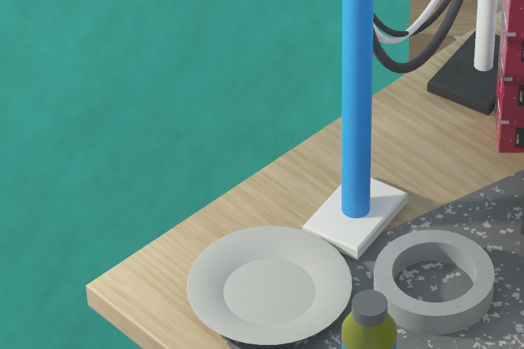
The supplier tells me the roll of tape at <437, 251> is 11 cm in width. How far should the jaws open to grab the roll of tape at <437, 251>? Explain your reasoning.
Real size ≈ 11.0 cm (given)
So the width is 11.0 cm.
